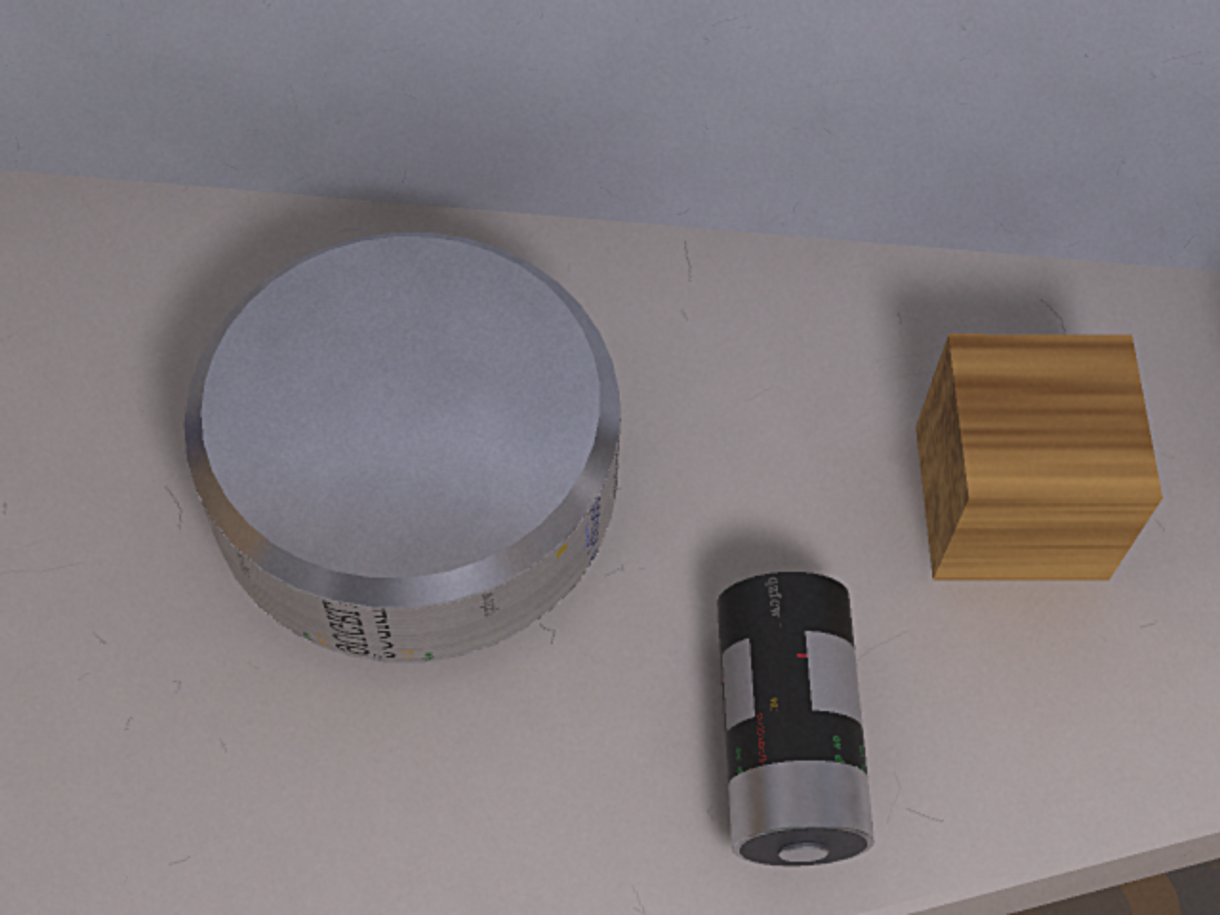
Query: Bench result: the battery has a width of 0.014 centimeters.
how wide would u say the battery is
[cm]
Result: 0.014 centimeters can't be right. It looks like about 2.5 centimeters.
